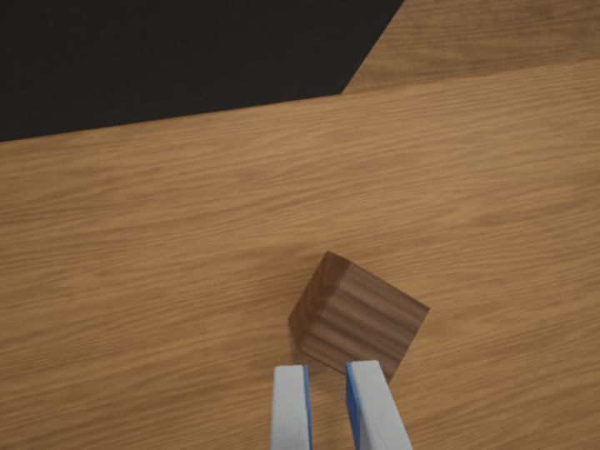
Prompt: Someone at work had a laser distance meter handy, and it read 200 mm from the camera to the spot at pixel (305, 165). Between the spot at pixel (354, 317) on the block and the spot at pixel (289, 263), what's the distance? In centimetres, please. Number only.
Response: 6.1

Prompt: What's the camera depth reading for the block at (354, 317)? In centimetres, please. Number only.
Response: 15.4

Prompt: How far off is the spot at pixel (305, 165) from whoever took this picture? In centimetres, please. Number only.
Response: 20

